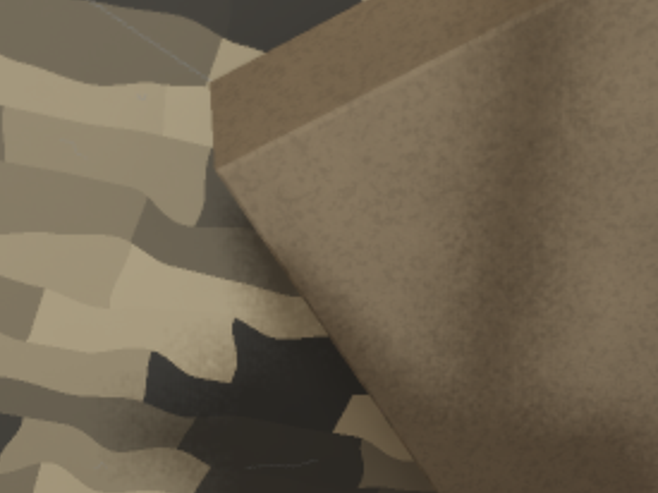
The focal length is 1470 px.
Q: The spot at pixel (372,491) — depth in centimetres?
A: roughly 33.4 centimetres
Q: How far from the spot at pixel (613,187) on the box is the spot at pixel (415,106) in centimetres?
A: roughly 3.8 centimetres
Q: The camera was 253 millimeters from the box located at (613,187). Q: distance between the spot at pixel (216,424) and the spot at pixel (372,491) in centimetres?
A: roughly 4.1 centimetres
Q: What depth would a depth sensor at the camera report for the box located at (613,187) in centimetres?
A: 25.3 centimetres
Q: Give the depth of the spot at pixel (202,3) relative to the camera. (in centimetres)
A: roughly 26 centimetres
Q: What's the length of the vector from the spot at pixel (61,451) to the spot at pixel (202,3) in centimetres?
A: roughly 11.1 centimetres
